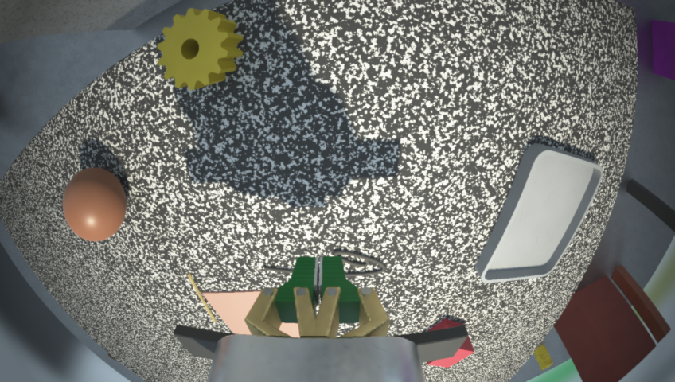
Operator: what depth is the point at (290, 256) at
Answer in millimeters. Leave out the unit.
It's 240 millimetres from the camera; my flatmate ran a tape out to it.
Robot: 240
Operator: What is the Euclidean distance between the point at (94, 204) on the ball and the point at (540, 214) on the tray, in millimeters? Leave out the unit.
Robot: 420
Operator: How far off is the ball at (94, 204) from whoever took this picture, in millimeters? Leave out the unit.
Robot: 150
